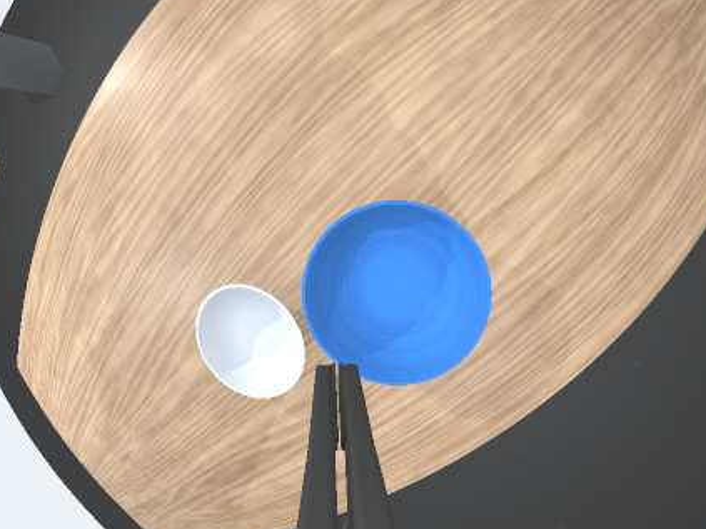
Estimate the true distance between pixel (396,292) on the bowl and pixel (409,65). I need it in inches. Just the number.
8
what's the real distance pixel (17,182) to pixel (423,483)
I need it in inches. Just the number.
118.9
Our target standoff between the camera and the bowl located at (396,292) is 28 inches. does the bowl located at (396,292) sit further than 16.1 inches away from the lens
No.
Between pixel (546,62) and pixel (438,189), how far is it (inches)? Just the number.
6.6
